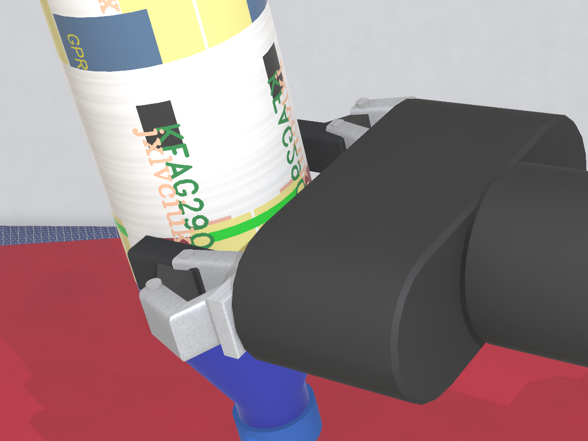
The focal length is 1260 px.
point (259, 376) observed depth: 413 mm
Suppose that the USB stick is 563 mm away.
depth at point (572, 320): 308 mm
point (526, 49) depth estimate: 3173 mm
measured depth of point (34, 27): 3170 mm
